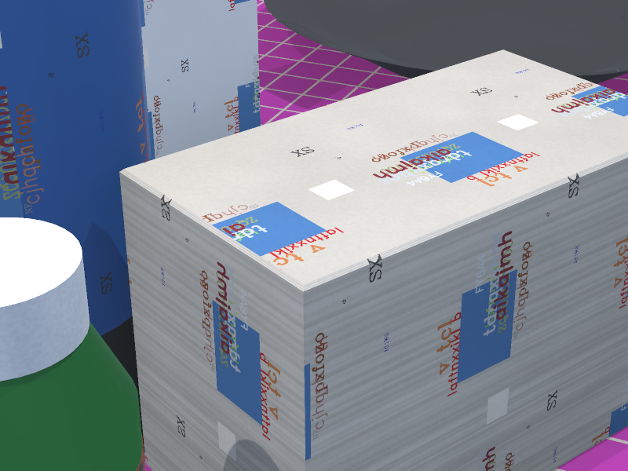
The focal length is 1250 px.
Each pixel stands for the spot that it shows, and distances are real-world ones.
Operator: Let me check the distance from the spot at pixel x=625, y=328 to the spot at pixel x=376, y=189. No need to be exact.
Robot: It comes to 0.08 meters.
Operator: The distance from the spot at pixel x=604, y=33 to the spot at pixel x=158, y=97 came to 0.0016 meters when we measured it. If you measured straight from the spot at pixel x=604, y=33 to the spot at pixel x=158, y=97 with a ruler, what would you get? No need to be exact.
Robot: I think there's been a mix-up: it looks like 0.23 meters, not 0.0016 meters.
